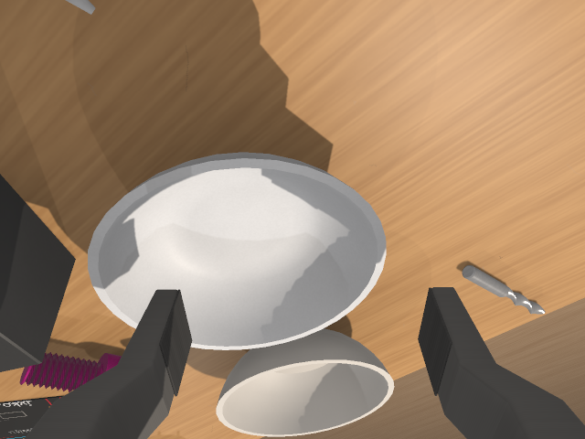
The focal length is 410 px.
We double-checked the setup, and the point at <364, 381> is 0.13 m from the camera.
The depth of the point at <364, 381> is 0.13 m.
